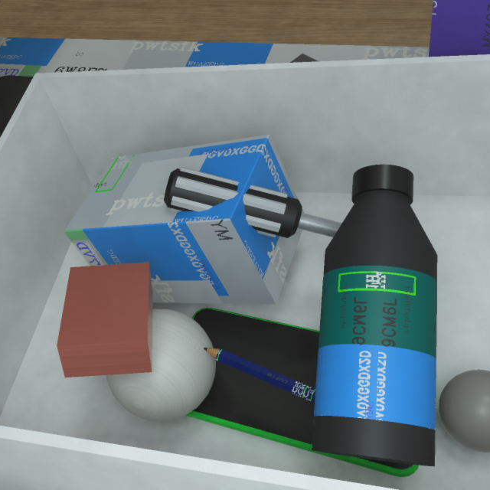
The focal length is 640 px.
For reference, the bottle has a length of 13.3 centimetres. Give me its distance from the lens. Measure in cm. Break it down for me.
Actual size = 13.3 cm, as given
Edge pixels: (373, 458), (391, 165)
Size in pixels = √((391 − 373)² + (458 − 165)²) = 294 px
Depth = focal length × actual size / size in pixels = 640 × 13.3 / 294 = 29.0 cm
